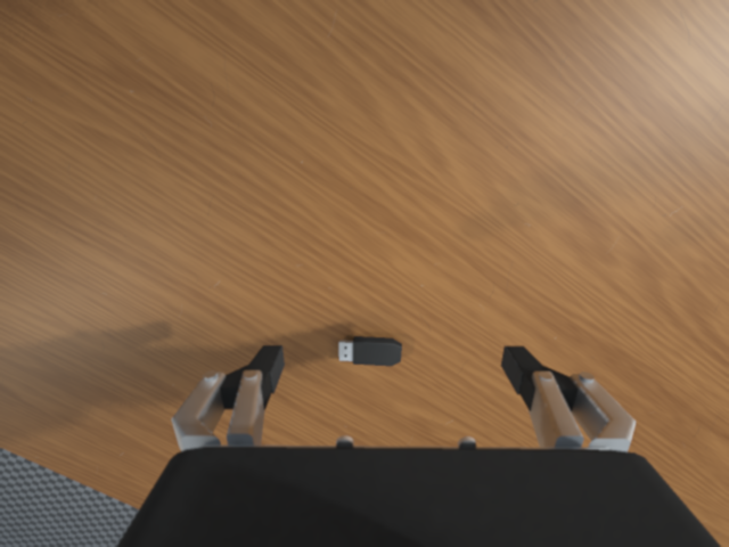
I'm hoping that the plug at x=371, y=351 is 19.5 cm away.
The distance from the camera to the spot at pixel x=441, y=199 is 18.8 cm.
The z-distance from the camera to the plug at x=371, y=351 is 21.9 cm.
